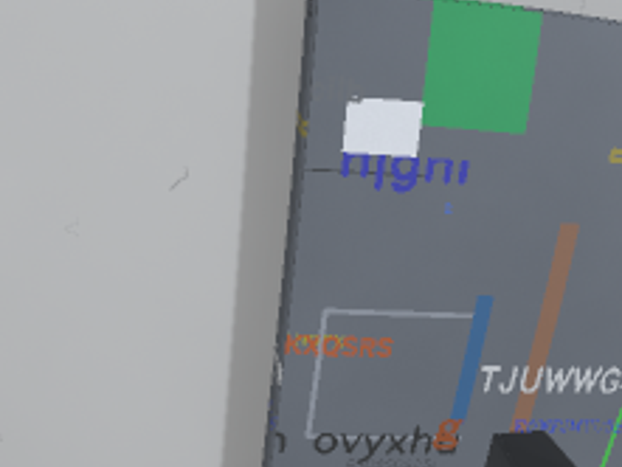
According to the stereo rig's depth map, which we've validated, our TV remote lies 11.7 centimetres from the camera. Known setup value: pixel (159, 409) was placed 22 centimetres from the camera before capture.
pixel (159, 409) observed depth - 22 centimetres
